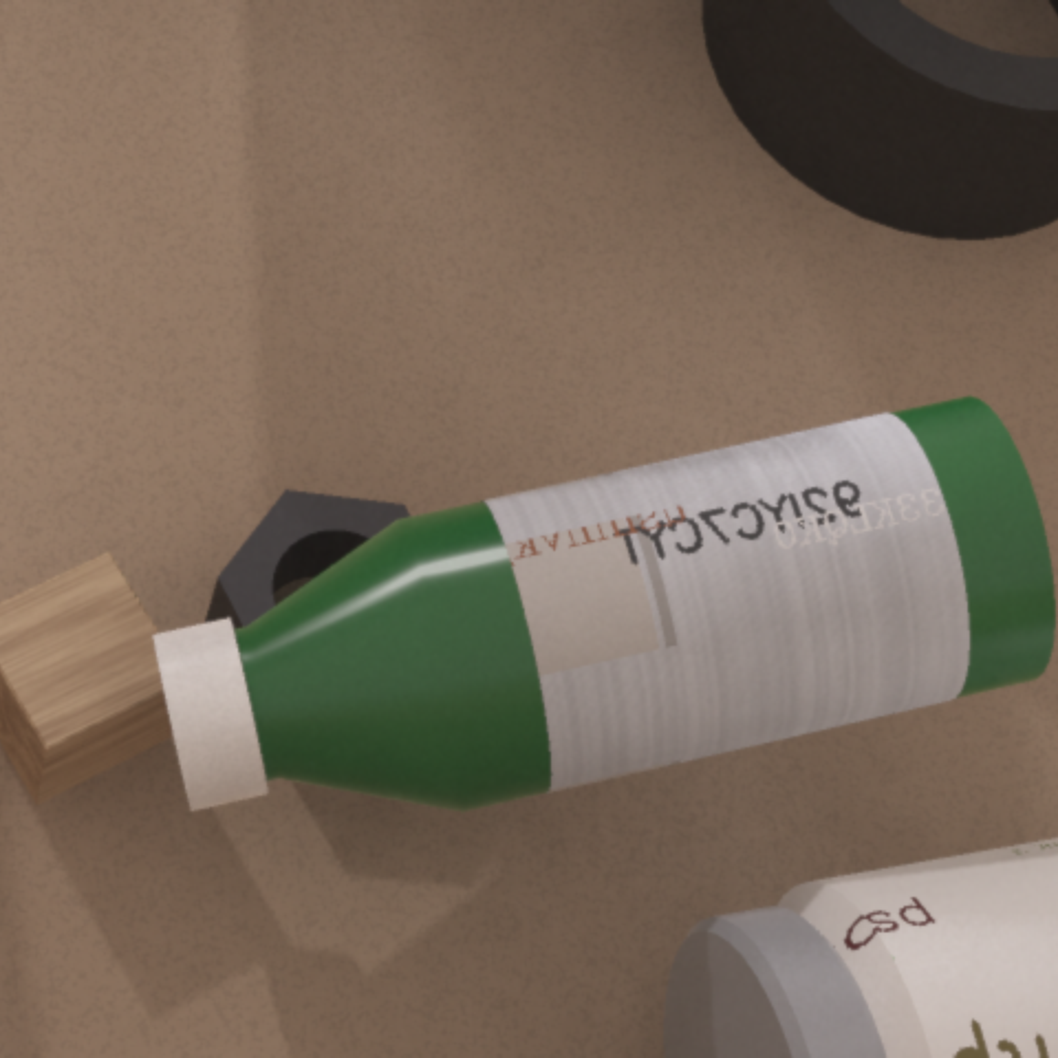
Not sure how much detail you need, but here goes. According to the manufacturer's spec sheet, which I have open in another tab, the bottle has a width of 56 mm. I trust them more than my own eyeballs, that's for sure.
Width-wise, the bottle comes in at 56 mm.
